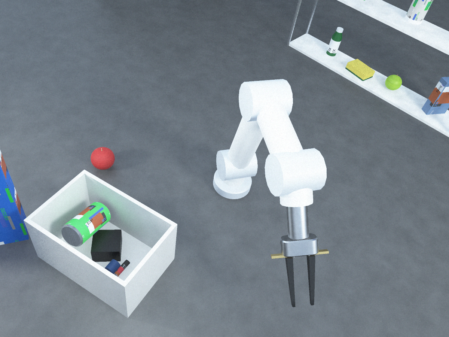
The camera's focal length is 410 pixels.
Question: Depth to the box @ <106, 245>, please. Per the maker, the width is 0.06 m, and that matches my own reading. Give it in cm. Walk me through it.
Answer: True size = 6.0 cm (given)
Endpoints: (91, 245), (121, 245)
Apparent size = 121 - 91 = 30 px
Distance from the camera = focal length * true size / apparent size = 410 * 6.0 / 30 = 82.0 cm
